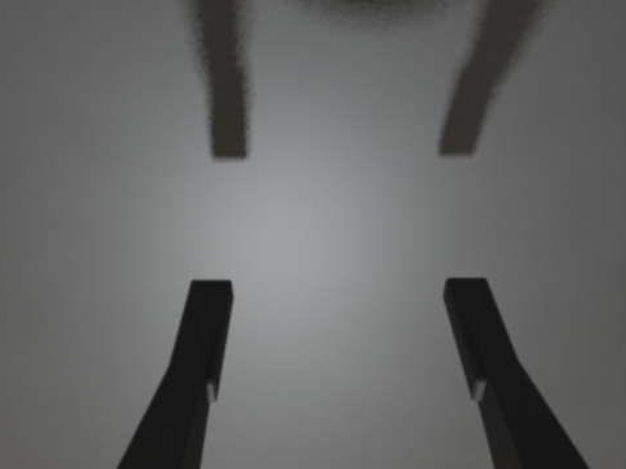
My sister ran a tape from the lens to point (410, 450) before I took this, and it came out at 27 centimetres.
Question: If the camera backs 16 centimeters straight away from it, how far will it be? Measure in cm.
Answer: 43 centimeters

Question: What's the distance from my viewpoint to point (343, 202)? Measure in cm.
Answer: Approximately 19.1 centimeters

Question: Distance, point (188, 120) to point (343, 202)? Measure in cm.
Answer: Approximately 5.9 centimeters

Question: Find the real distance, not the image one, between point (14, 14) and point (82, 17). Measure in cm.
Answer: Approximately 1.9 centimeters

